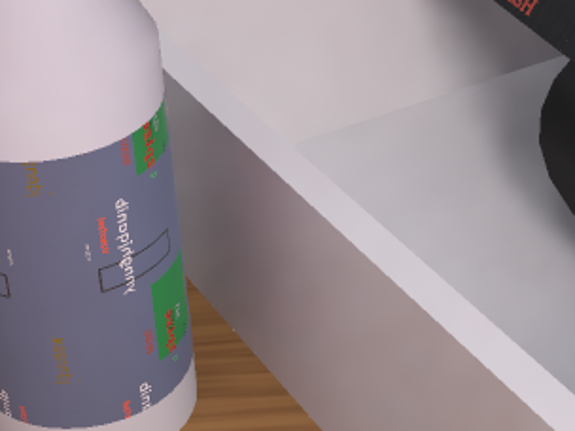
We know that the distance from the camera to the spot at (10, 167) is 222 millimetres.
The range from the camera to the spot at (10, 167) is 222 millimetres.
